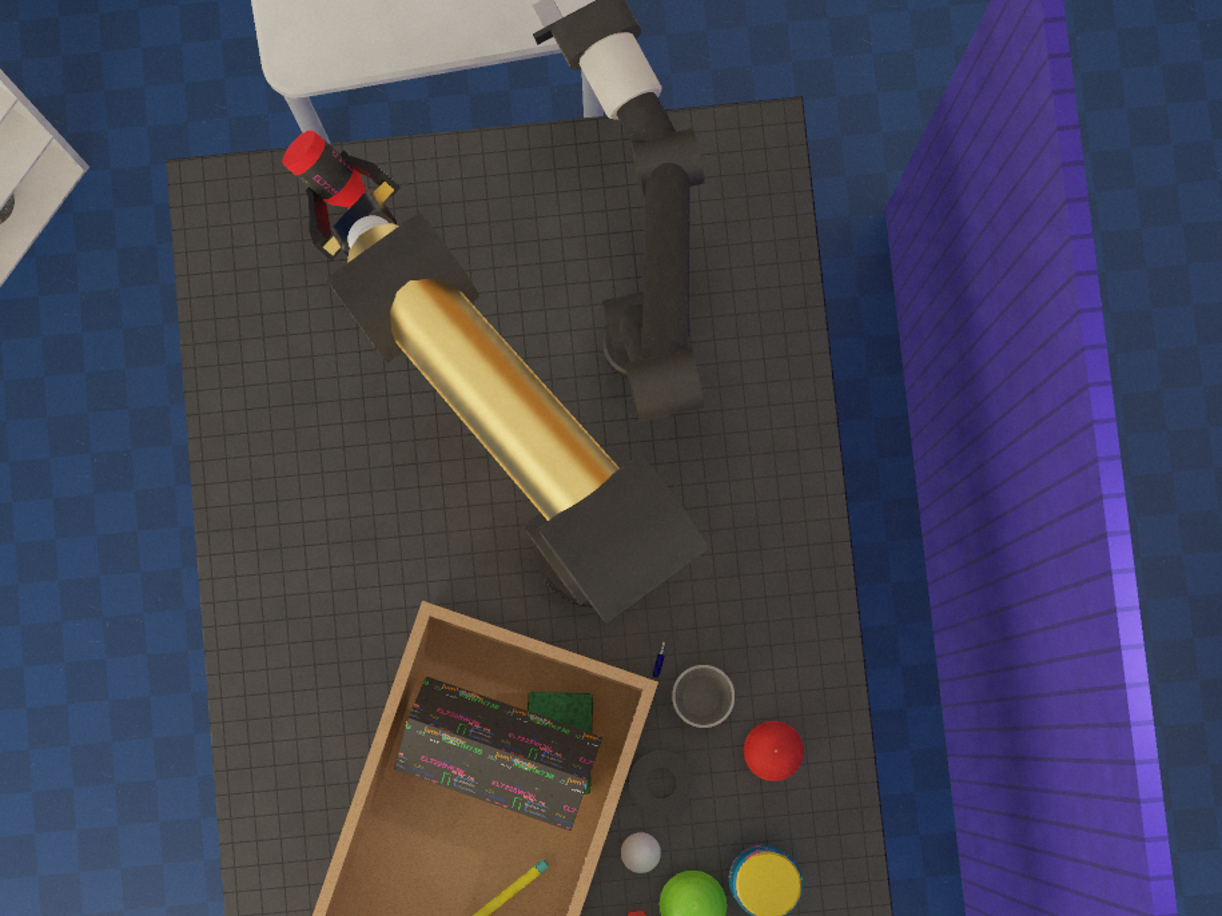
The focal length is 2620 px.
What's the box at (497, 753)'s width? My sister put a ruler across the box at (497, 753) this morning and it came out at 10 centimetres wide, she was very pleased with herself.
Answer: 10 centimetres
